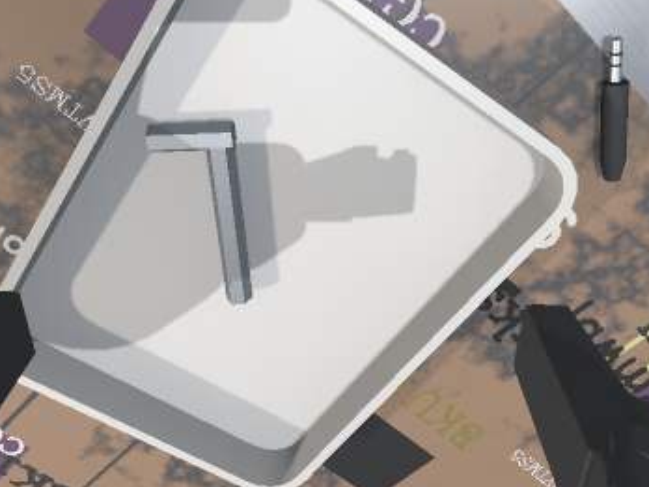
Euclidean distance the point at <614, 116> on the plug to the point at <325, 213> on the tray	9.9 centimeters
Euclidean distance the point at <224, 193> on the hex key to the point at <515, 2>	10.9 centimeters
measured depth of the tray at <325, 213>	21 centimeters
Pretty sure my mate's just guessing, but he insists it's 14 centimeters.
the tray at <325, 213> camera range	21 centimeters
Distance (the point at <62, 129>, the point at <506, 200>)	15.3 centimeters
